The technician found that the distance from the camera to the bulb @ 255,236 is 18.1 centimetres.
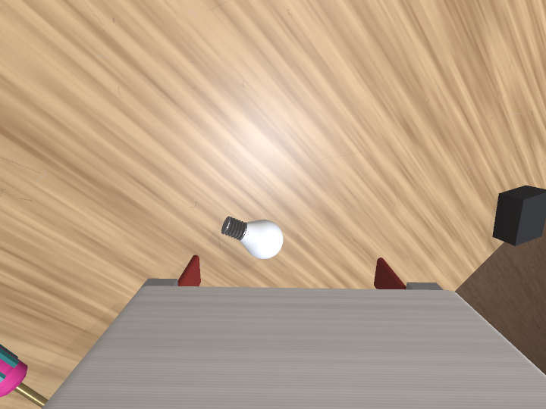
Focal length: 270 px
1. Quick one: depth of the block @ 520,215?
25.4 centimetres
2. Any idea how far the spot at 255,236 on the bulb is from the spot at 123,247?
9.2 centimetres
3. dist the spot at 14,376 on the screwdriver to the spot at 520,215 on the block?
42.7 centimetres
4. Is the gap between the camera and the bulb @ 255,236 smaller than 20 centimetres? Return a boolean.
true
